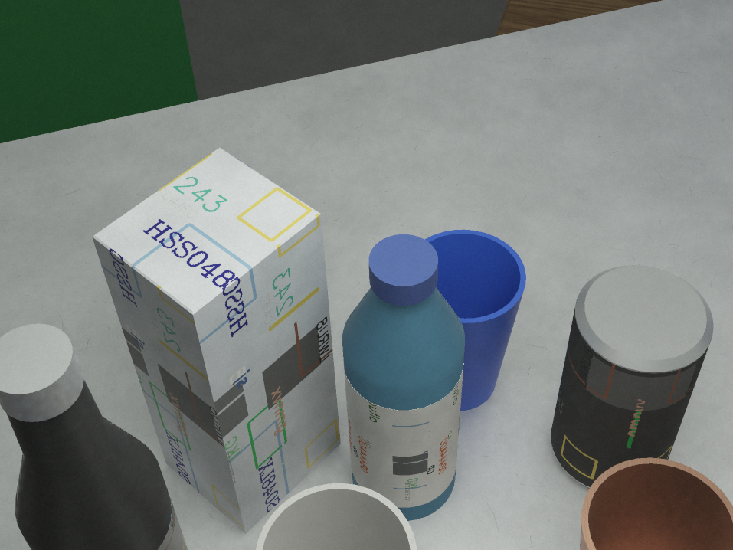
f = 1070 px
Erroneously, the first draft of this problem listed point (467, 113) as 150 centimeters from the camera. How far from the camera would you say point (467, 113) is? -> 79.3 centimeters.
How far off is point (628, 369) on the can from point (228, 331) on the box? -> 18.7 centimeters.
